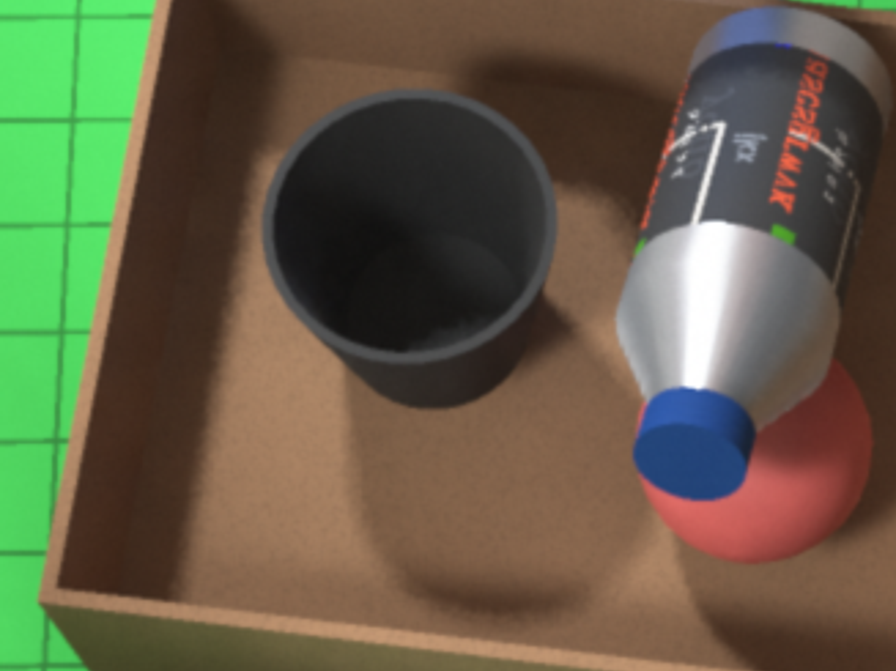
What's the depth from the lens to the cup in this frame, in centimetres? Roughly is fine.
106 centimeters

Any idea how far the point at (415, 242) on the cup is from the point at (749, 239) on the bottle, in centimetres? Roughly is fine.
16 centimeters

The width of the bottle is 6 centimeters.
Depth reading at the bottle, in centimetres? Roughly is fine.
100 centimeters

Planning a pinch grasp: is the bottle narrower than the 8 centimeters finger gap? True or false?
true

